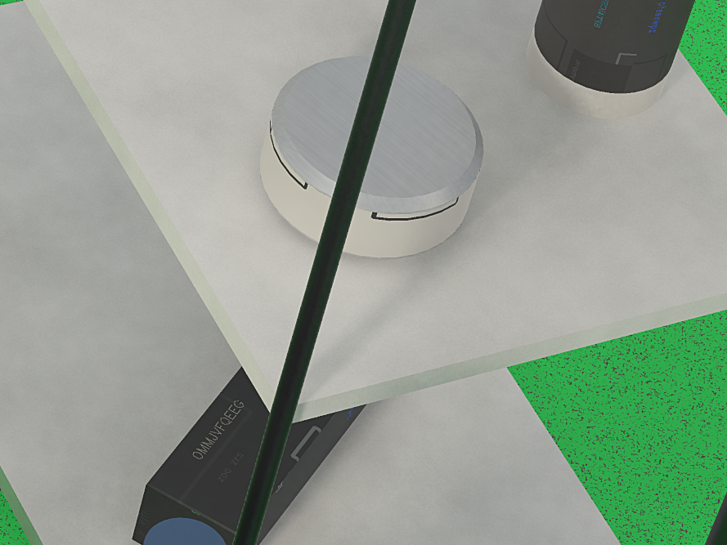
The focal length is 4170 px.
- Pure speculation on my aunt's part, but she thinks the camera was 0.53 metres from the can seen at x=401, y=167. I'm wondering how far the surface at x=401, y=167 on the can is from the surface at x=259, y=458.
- Approximately 0.13 metres.
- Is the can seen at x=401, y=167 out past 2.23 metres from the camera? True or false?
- False.
